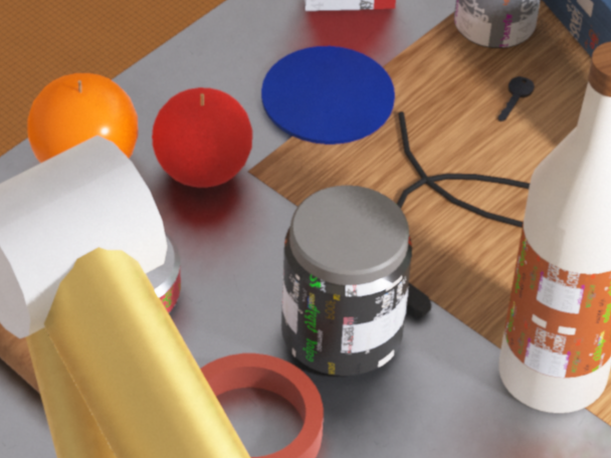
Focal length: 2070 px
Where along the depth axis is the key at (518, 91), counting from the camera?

Around 64.3 inches

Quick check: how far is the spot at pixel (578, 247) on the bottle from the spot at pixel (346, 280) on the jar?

Around 6.3 inches

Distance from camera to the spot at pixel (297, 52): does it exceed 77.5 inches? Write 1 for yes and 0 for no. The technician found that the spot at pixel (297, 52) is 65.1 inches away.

0

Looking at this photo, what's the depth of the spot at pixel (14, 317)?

Around 35.6 inches

